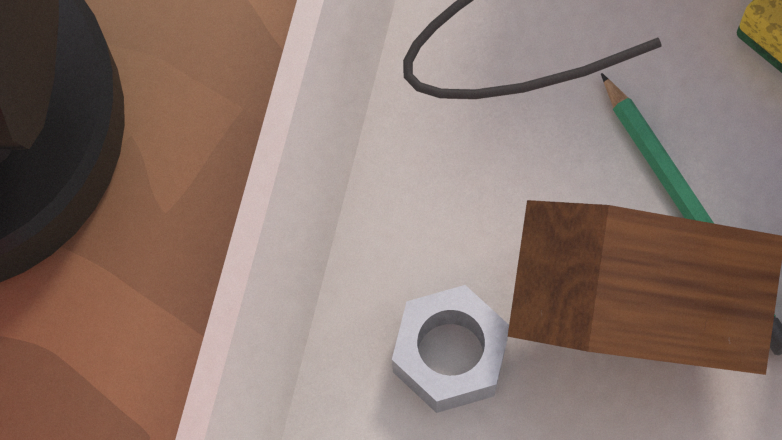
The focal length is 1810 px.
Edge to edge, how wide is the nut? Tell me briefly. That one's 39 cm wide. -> That 39 cm doesn't fit this picture. I'd estimate 39mm.
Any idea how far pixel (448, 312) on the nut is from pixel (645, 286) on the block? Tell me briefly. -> That's roughly 88mm.
